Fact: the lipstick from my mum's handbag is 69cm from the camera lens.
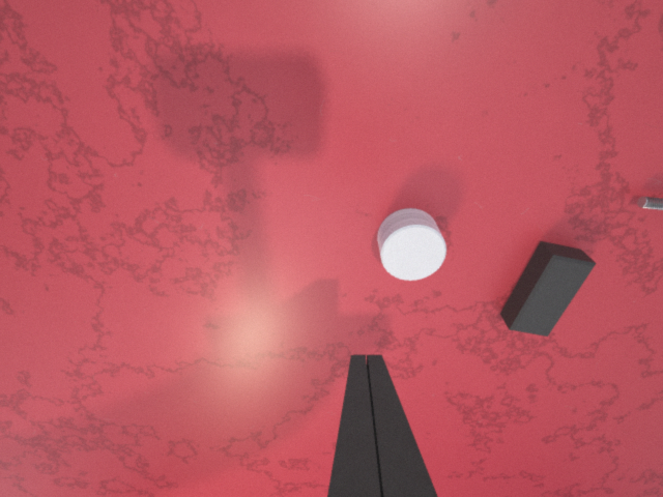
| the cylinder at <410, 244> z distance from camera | 19.6cm |
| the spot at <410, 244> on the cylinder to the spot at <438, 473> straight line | 24.6cm |
